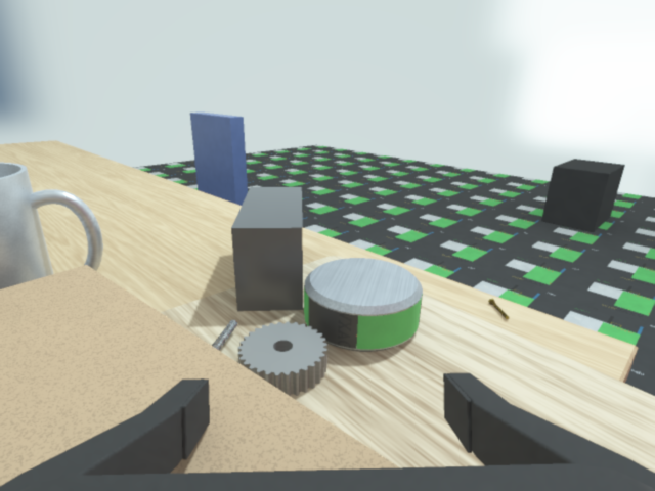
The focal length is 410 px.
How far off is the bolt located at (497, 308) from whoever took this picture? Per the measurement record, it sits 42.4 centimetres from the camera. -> No need to estimate: it's 42.4 centimetres.
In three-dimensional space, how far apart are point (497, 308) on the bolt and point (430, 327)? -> 8.5 centimetres
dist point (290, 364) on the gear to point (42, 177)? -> It comes to 96.4 centimetres.
